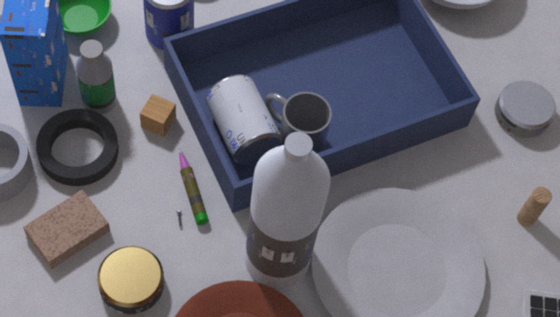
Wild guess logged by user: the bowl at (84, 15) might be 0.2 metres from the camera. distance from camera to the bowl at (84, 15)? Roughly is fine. 1.5 metres
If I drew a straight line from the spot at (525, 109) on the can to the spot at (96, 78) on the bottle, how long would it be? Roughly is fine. 0.6 metres
